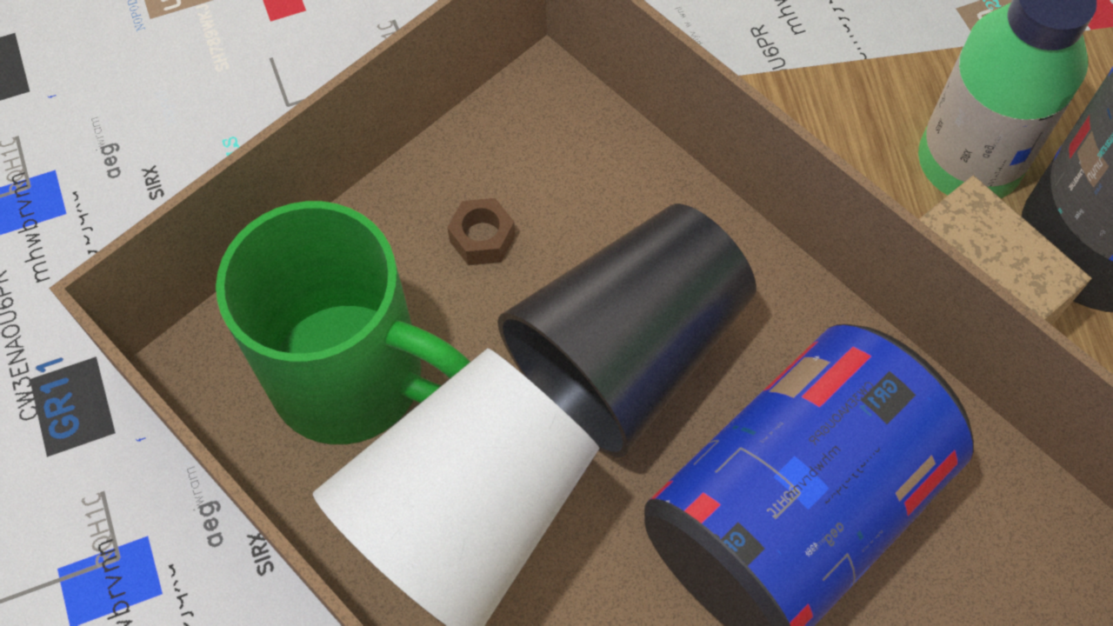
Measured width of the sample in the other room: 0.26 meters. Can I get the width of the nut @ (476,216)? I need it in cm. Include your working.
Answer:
Depth ≈ 55.2 cm
Opposite edges: (448, 234), (514, 228)
Apparent size = √((514 - 448)² + (234 - 228)²) = 66 px
Focal length ≈ 1260 px
Physical size = depth × apparent size / focal length = 55.2 × 66 / 1260 = 2.9 cm
